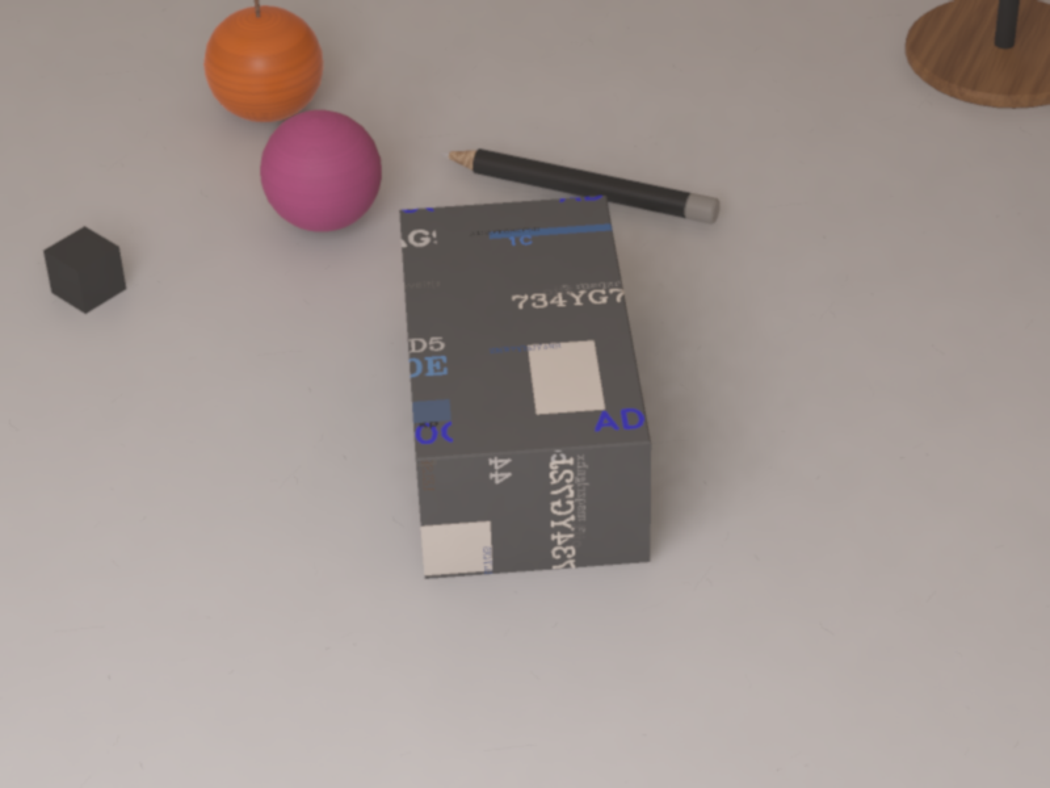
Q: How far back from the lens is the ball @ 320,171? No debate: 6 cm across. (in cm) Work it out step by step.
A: True size = 6.0 cm (as stated)
Edge pixels: (260, 170), (381, 170)
Size in pixels = 381 - 260 = 121 px
Focal length ~ 2380 px
Depth = focal length * true size / size in pixels = 2380 * 6.0 / 121 = 118.0 cm
